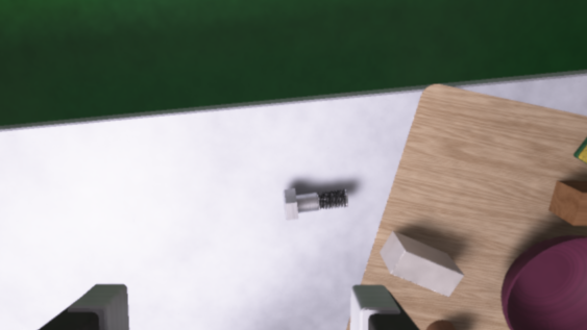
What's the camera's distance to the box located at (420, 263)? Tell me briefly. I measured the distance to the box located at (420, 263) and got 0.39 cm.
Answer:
About 0.385 meters, going by the photo. Is 0.39 cm a typo?
